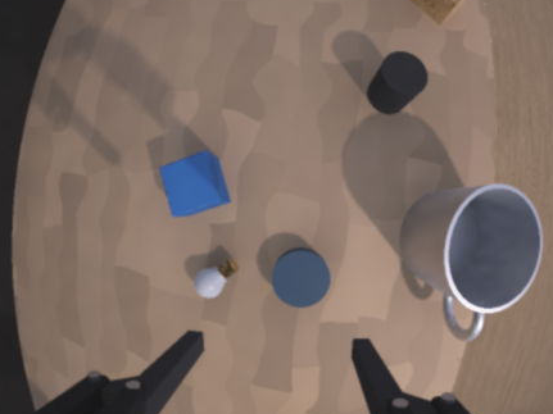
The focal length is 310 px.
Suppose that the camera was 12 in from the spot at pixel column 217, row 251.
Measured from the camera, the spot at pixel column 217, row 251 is 12 in away.
